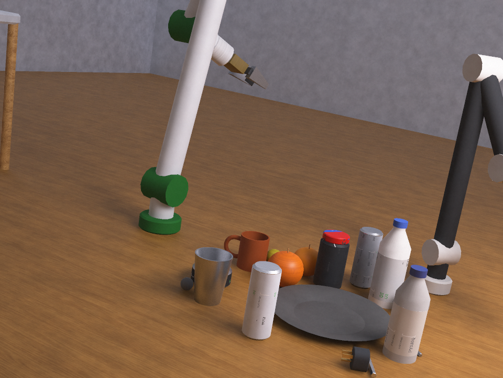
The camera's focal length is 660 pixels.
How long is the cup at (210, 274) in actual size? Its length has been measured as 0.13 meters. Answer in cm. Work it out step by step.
True size = 13.0 cm (your figure)
No estimate is needed, so the answer is 13.0 cm.
